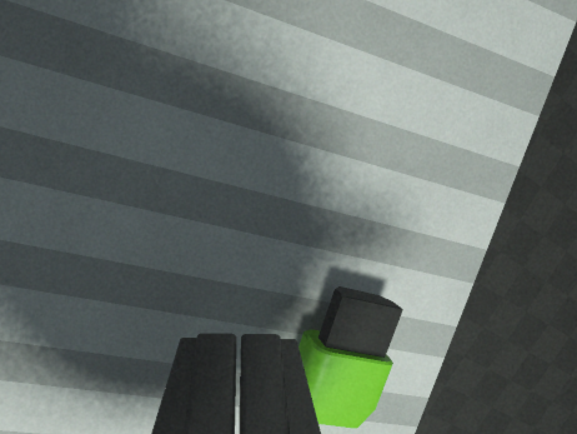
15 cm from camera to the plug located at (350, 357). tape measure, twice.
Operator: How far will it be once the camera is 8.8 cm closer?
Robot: 6.2 cm
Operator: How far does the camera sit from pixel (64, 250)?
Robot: 13.5 cm
